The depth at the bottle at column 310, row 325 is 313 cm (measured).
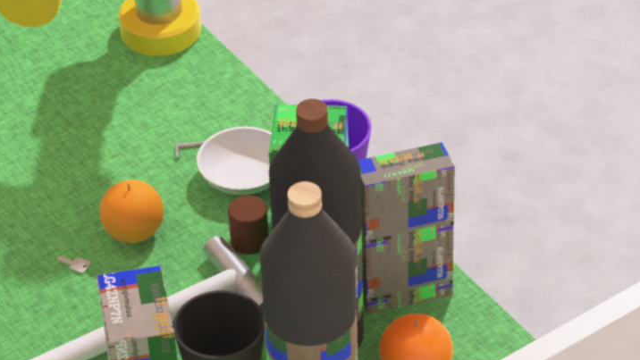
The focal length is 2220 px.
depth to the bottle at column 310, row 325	313 cm
